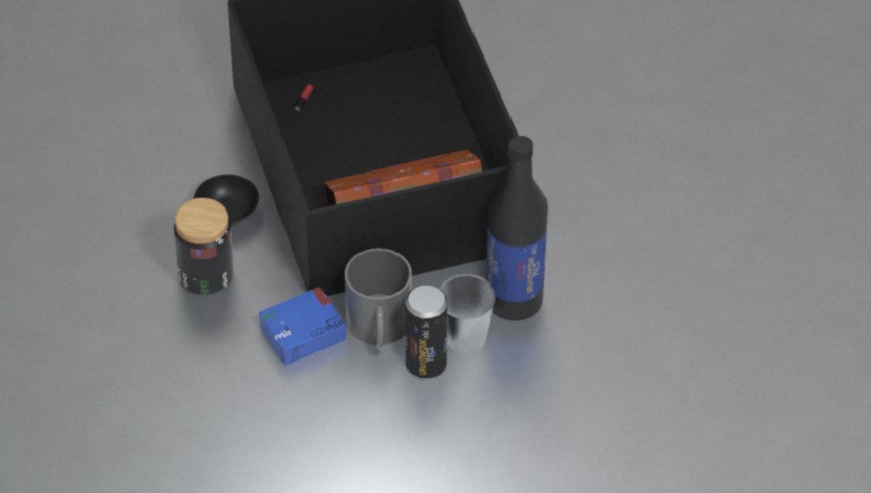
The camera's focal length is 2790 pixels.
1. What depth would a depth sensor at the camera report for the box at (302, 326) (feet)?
12 feet
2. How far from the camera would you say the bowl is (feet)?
12 feet
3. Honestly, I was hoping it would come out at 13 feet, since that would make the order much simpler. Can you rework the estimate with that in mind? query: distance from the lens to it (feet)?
12 feet
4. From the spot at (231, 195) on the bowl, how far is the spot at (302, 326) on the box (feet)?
1 foot
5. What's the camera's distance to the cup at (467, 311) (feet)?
12 feet
